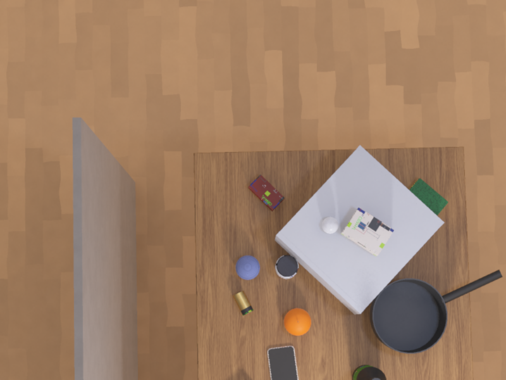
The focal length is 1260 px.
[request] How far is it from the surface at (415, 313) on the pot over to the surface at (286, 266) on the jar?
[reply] 0.39 meters.
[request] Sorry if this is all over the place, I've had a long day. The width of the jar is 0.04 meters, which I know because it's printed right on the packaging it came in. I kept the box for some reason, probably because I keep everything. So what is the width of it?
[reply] 0.04 meters.
